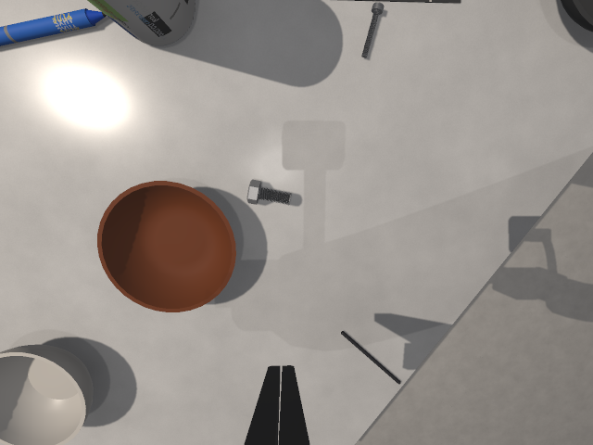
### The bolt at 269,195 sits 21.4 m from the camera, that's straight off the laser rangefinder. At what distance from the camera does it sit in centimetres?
About 21.4 cm, going by the photo. Is 21.4 m a typo?

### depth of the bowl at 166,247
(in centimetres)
~22.7 cm.

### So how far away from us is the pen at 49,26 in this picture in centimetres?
~18.9 cm.

